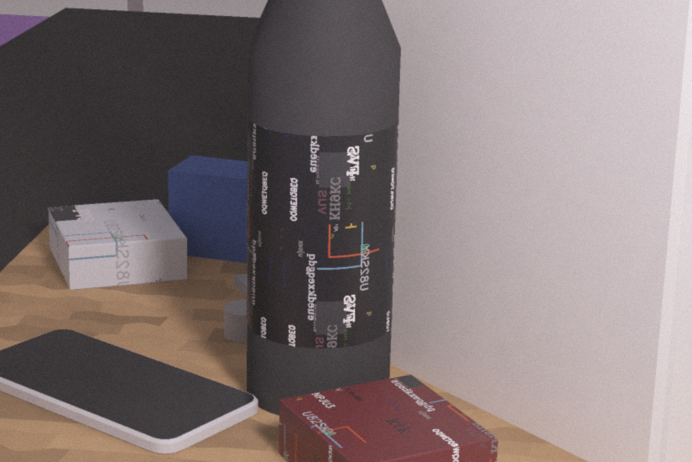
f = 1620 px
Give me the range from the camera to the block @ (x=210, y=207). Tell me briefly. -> Looks like 1050 mm.
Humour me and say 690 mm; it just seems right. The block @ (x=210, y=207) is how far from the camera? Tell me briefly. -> Roughly 1050 mm.
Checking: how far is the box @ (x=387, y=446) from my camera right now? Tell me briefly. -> About 733 mm.
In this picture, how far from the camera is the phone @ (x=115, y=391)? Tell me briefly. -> I'd estimate 838 mm.
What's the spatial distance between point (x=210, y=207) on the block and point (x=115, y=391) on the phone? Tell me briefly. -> I'd say 236 mm.
